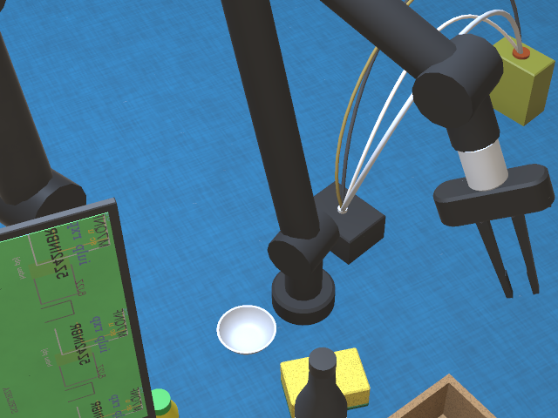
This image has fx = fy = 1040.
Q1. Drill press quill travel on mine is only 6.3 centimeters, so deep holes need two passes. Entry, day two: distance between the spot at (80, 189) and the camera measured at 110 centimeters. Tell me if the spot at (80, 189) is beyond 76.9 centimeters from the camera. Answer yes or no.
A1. yes

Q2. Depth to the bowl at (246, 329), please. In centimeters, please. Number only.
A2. 112.1

